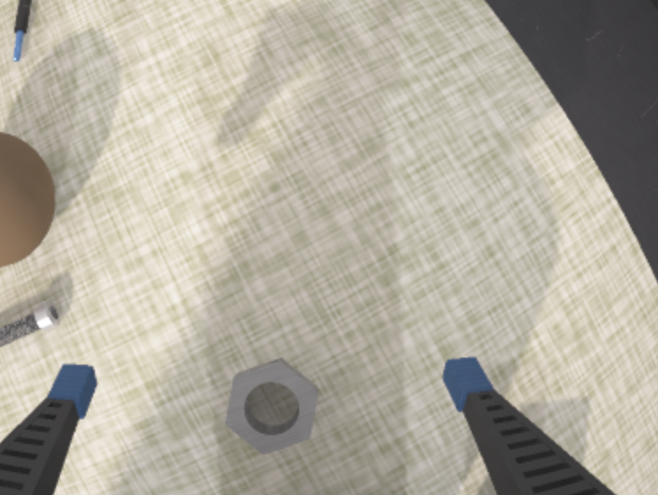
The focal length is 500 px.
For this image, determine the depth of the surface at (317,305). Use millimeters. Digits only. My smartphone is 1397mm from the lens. 205
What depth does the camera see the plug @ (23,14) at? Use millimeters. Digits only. 205
